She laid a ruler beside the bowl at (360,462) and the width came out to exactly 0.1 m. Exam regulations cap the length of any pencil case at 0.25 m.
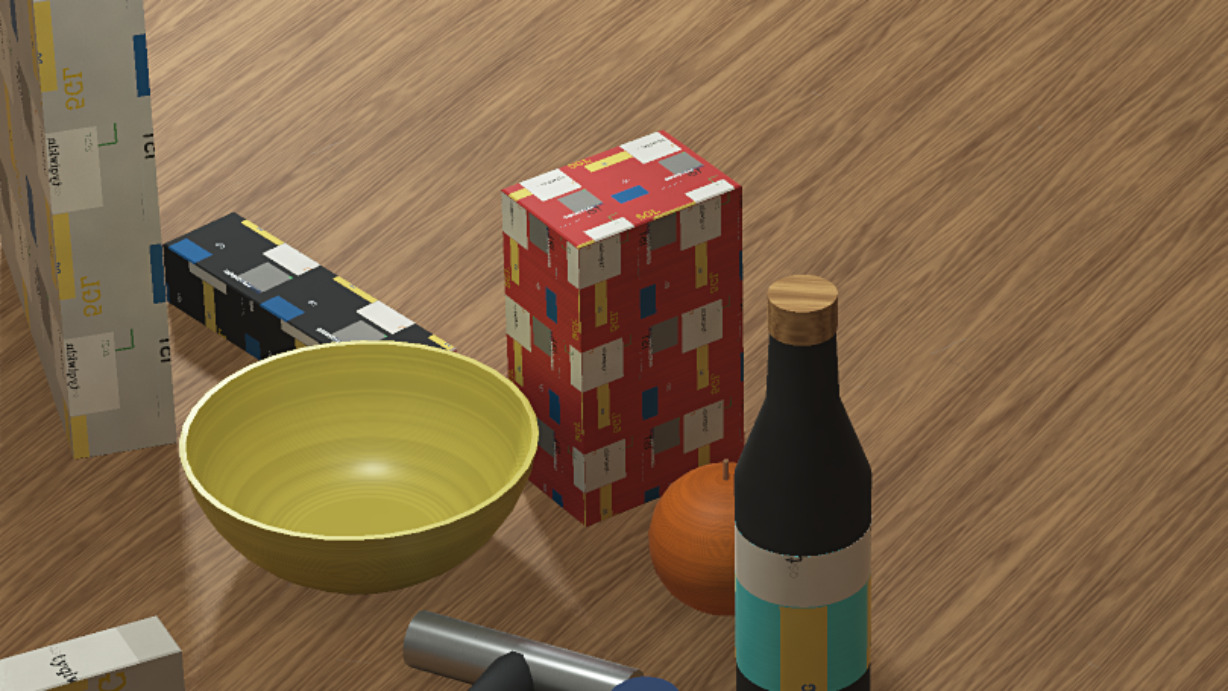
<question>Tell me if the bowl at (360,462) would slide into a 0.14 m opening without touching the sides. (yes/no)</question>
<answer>Yes</answer>
